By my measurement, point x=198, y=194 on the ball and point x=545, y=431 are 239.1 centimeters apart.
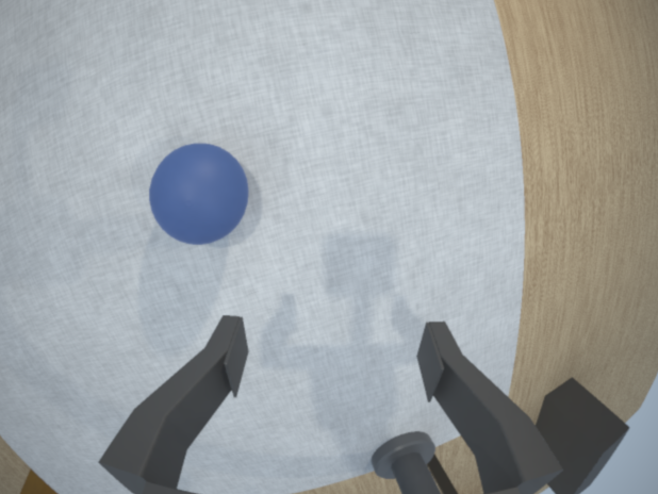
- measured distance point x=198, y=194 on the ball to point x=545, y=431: 239.1 centimeters
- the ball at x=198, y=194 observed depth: 15.4 centimeters
